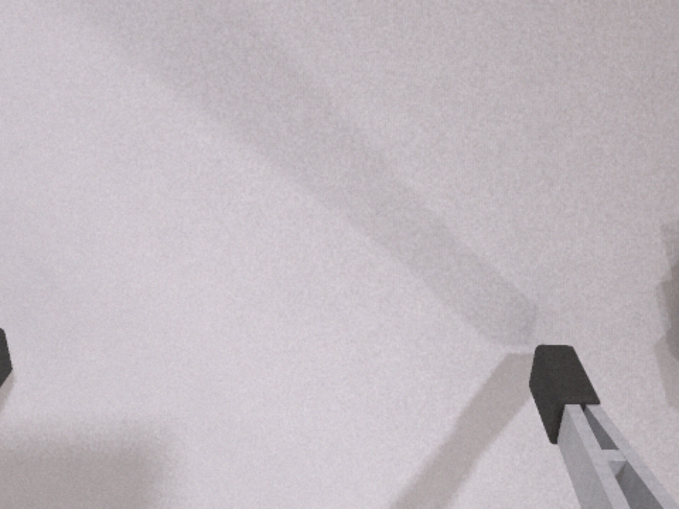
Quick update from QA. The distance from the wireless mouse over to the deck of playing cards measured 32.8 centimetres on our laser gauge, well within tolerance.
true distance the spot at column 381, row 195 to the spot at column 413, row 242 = 1 centimetre
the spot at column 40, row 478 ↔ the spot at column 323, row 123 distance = 9.9 centimetres
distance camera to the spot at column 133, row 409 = 14 centimetres
